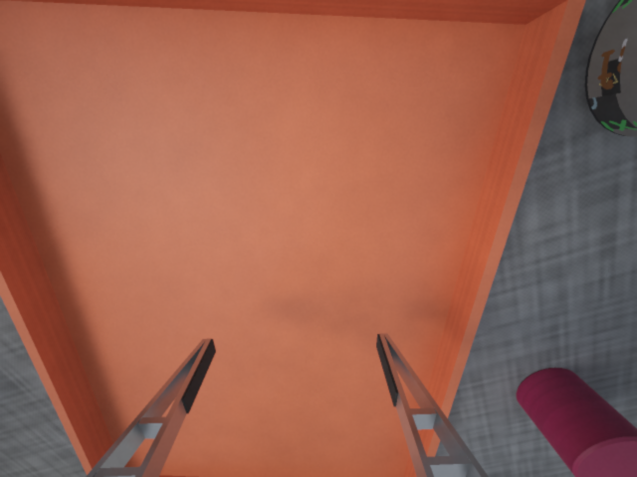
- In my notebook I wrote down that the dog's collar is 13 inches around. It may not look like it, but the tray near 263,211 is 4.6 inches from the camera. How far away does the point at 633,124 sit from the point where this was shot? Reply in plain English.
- The camera is 3.6 inches from the point at 633,124.
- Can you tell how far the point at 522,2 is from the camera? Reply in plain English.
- It's 3.1 inches away.
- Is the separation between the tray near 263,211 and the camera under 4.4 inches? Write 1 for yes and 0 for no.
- 0
